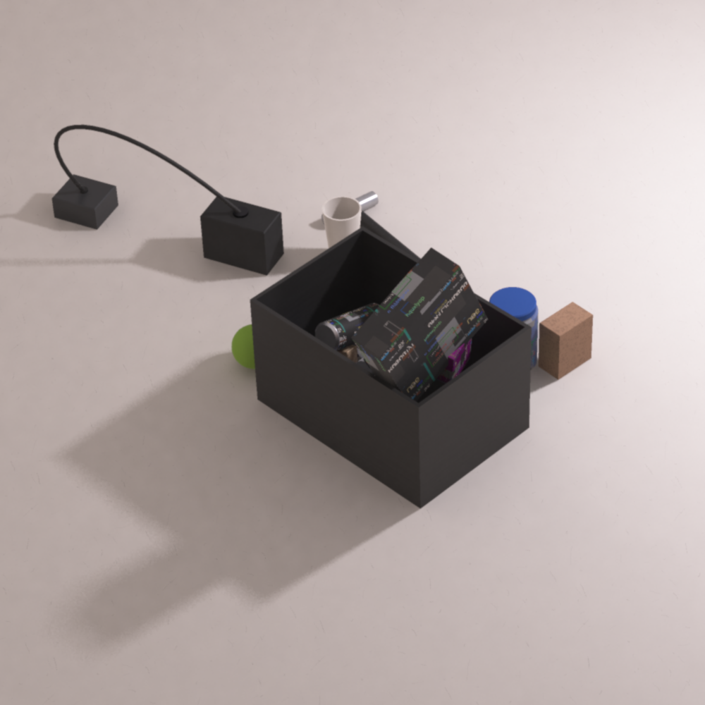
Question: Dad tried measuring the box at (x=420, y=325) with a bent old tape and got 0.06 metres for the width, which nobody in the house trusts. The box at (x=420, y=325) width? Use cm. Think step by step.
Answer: Distance from the camera ≈ 386.9 cm
Opposite edges: (377, 377), (465, 276)
Span in the image = √((465 − 377)² + (377 − 276)²) = 134 px
Focal length ≈ 2490 px
True span = distance from the camera × span in the image ÷ focal length = 386.9 × 134 ÷ 2490 = 20.8 cm
